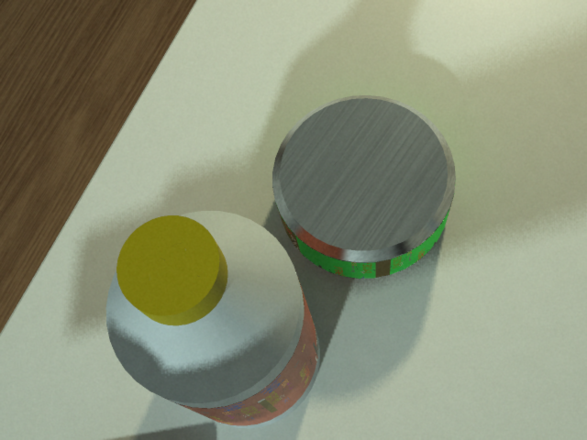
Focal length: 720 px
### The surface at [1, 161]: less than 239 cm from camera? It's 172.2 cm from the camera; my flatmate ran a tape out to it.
Yes

